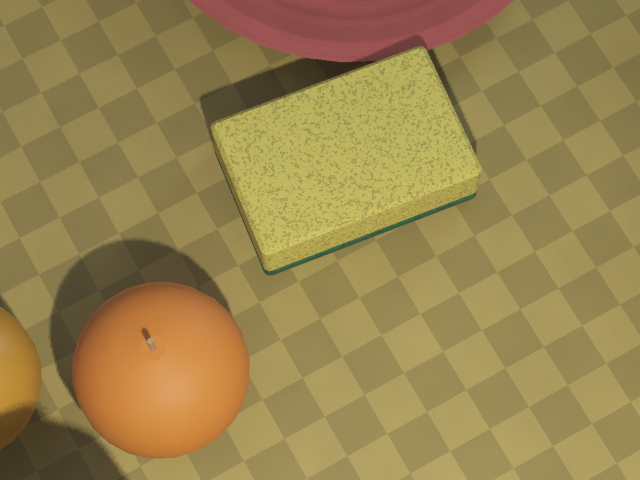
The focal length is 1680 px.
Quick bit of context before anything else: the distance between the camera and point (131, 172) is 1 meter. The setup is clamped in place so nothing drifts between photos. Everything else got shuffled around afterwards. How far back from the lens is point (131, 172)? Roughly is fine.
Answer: 1 meter
